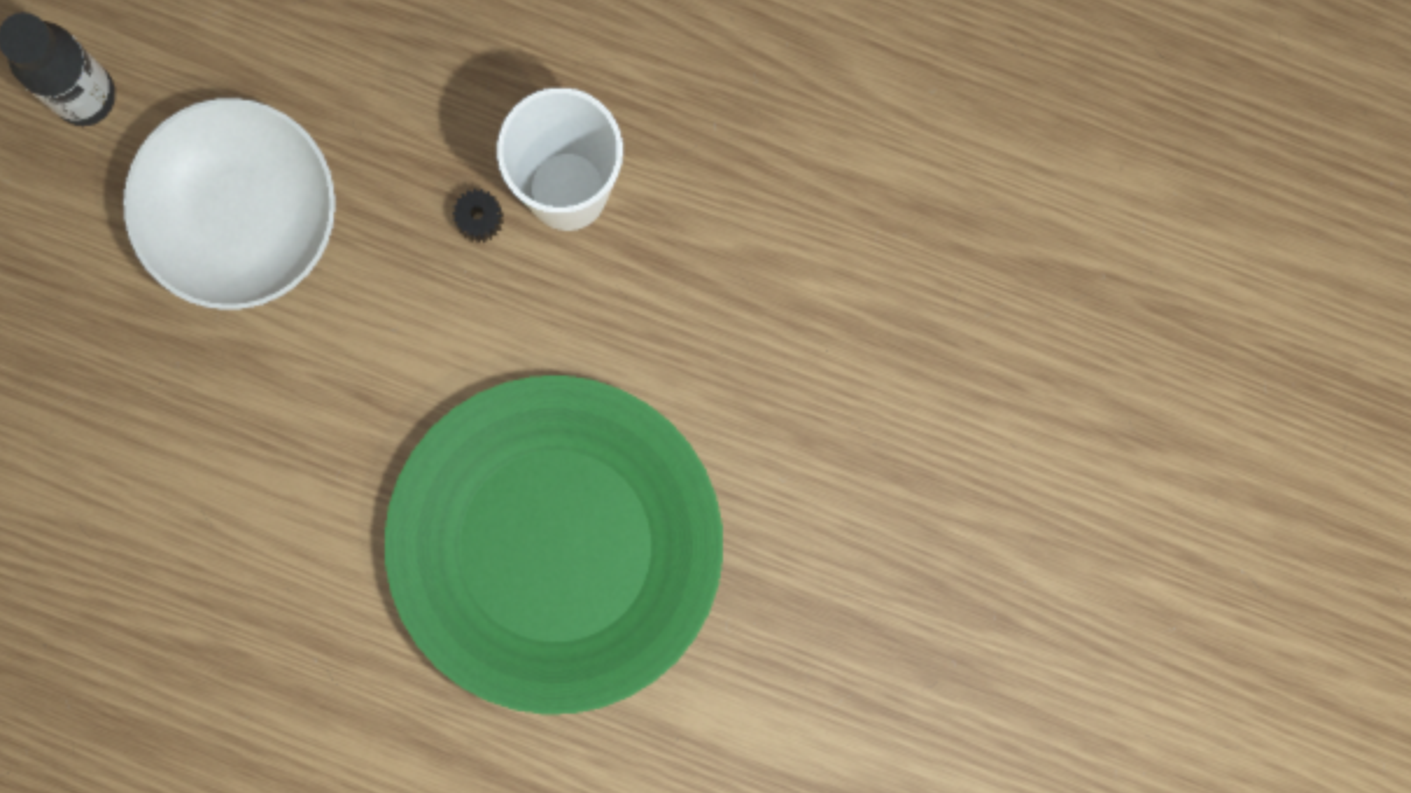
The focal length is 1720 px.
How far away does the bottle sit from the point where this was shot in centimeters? 102.3 centimeters
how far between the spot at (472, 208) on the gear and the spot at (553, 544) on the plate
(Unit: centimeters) 21.8 centimeters
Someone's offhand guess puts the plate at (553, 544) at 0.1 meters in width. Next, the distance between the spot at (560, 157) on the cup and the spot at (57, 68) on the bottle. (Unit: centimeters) 30.8 centimeters
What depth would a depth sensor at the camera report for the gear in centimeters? 109 centimeters
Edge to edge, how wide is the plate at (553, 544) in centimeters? 21.2 centimeters
